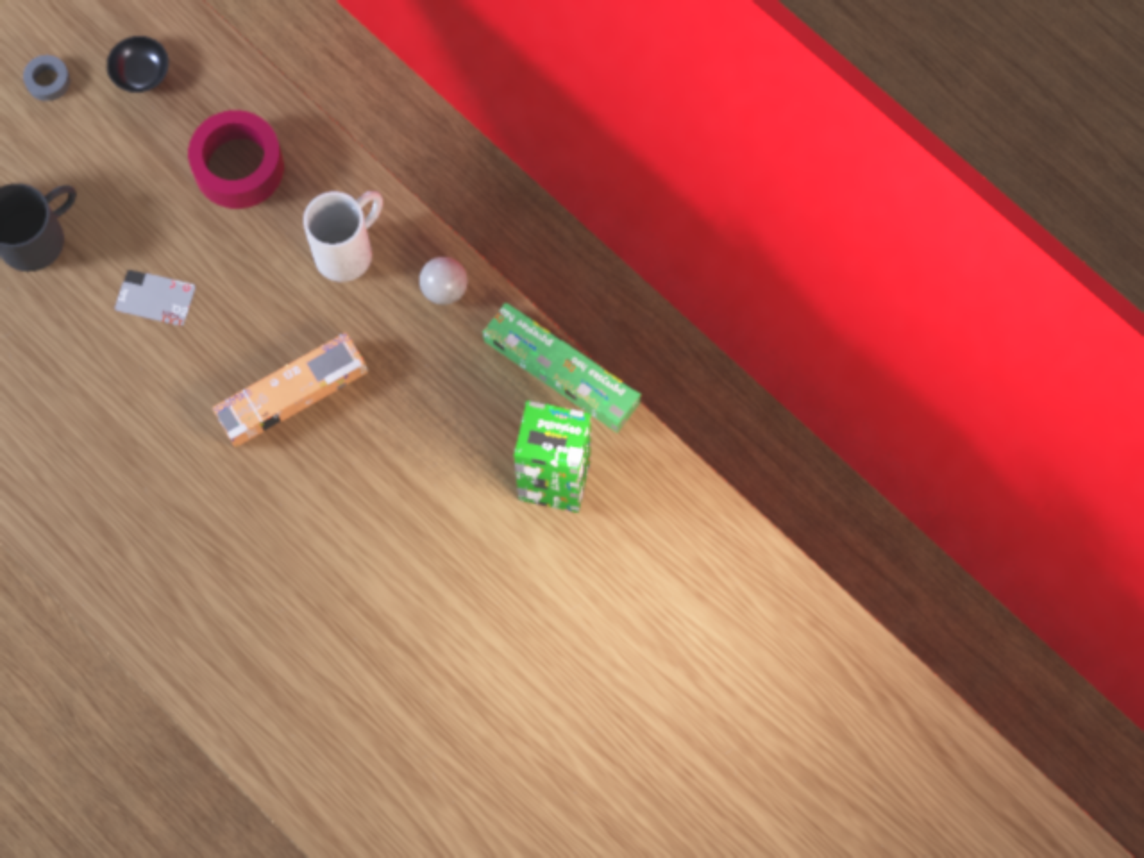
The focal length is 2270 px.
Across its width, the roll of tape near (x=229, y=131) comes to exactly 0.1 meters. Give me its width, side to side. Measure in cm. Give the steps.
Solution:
Actual size: about 10.0 cm (your figure)
No estimate is needed, so the answer is 10.0 cm.
